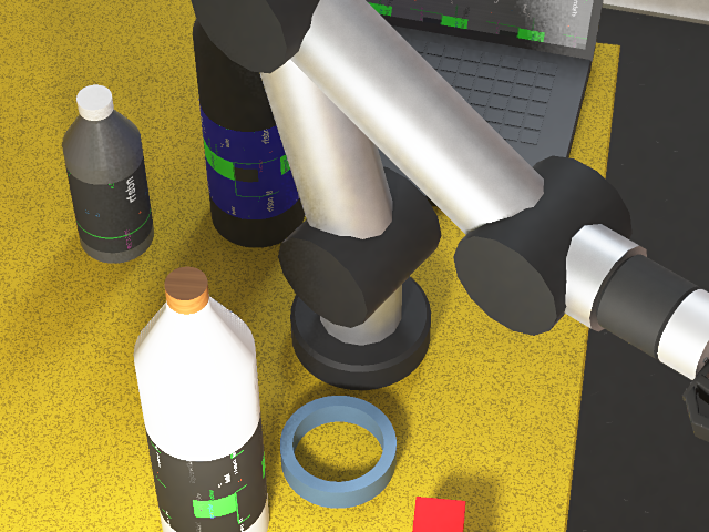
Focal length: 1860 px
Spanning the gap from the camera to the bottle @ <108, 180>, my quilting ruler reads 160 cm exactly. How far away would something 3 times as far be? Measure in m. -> 4.8 m
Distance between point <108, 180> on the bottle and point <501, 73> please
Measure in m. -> 0.43 m
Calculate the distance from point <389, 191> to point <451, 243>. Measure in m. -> 0.21 m
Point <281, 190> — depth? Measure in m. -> 1.65 m
